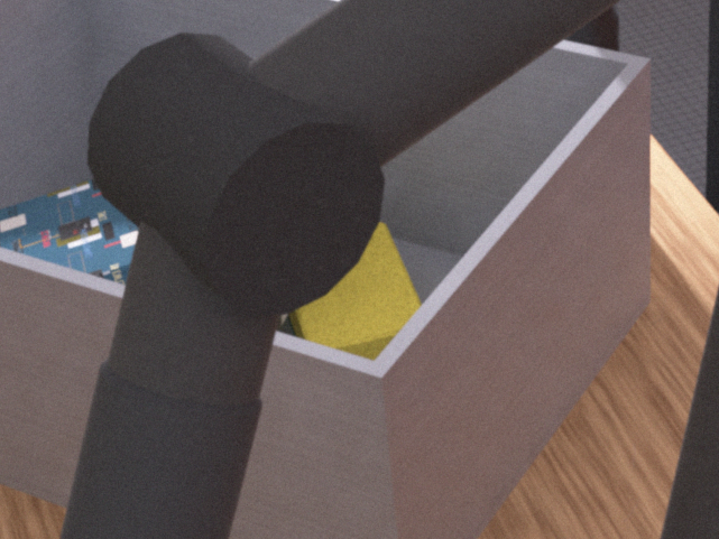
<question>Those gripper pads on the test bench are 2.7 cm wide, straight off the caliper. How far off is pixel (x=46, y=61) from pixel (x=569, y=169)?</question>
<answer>About 39.7 cm.</answer>
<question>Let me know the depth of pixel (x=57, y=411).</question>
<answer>About 111.7 cm.</answer>
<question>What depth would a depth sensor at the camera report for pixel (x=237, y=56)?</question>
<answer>About 67.5 cm.</answer>
